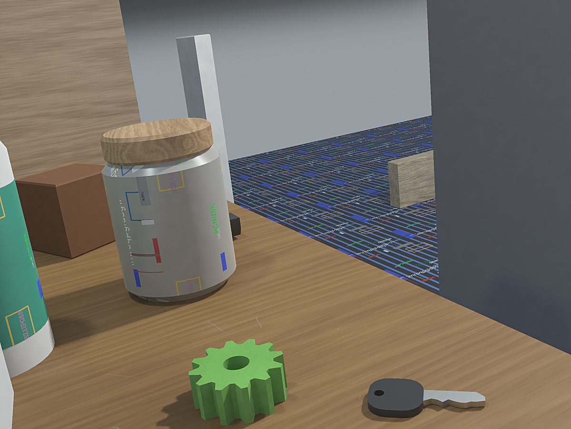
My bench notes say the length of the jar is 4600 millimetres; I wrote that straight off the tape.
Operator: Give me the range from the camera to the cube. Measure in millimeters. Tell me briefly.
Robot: 438 millimetres.
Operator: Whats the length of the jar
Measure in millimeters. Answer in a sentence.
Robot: About 104 millimetres, going by the photo. Is 4600 millimetres a typo?
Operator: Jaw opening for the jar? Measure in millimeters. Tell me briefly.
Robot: Close to 64 millimetres.
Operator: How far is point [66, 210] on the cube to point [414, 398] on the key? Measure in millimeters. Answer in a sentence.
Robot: It comes to 294 millimetres.
